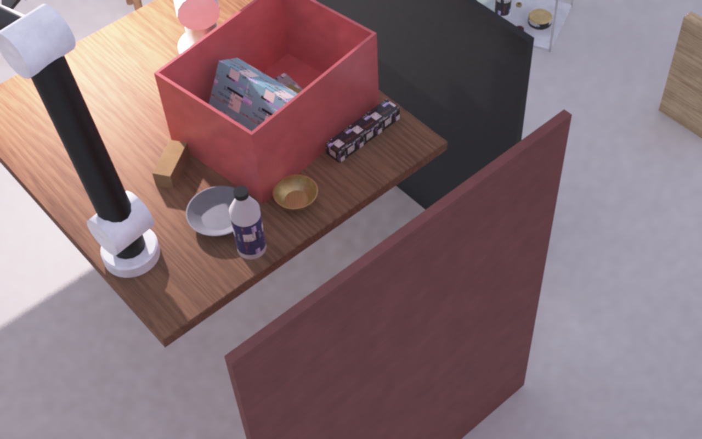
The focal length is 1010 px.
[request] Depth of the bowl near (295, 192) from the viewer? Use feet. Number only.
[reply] 7
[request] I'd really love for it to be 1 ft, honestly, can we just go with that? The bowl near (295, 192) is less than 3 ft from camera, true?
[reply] no
